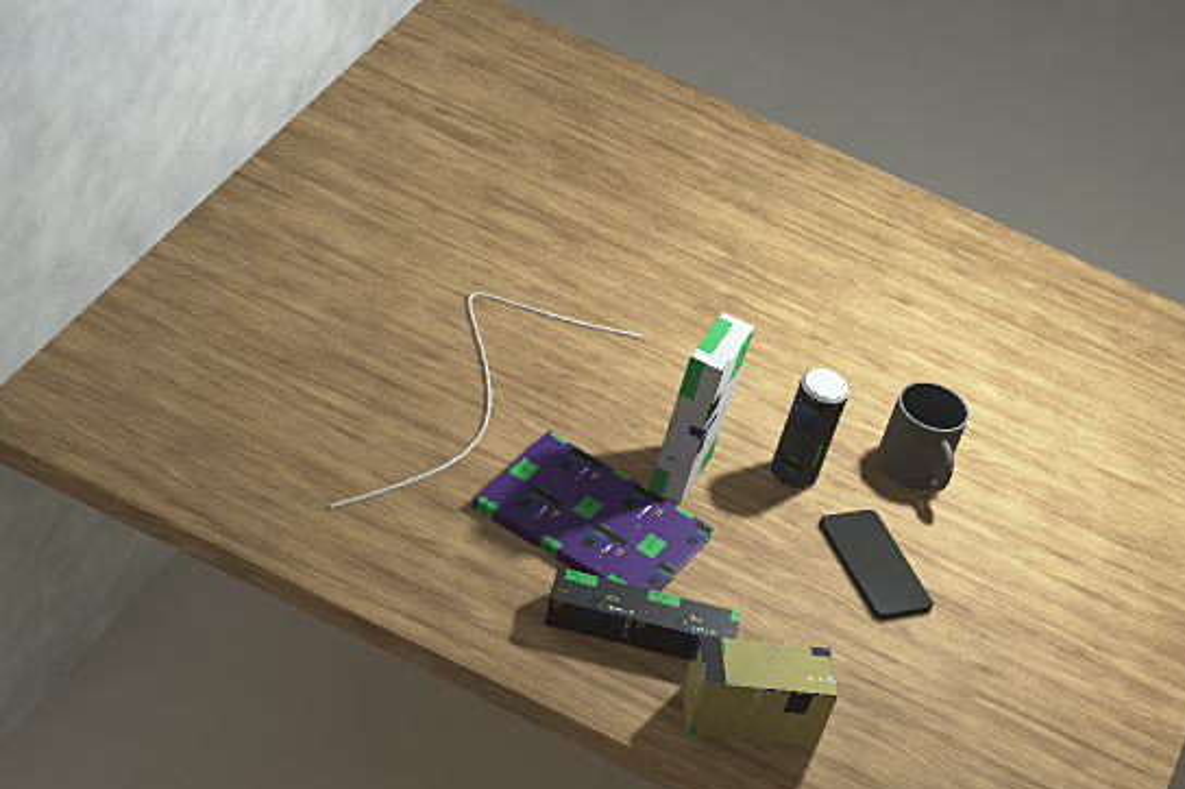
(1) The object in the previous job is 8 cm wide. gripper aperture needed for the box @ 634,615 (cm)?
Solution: 5 cm.
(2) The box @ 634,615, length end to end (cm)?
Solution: 17 cm.
